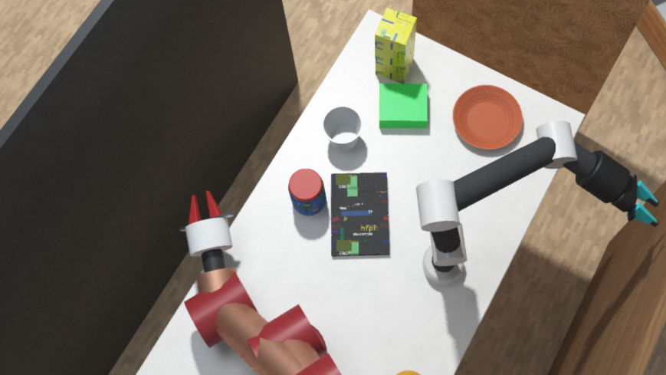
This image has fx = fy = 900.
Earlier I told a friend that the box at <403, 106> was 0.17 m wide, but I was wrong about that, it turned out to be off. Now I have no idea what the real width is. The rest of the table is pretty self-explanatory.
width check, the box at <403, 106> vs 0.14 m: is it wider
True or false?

false

